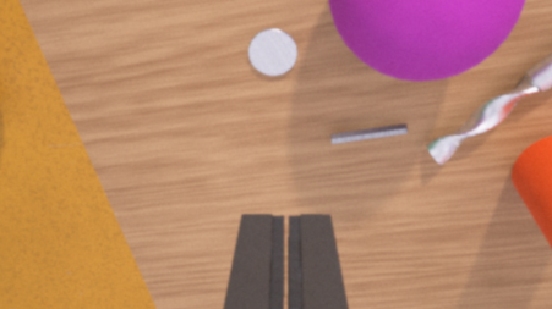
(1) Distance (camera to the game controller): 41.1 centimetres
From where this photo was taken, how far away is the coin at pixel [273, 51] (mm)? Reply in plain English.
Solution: The scene depth at the coin at pixel [273, 51] is 190 mm.
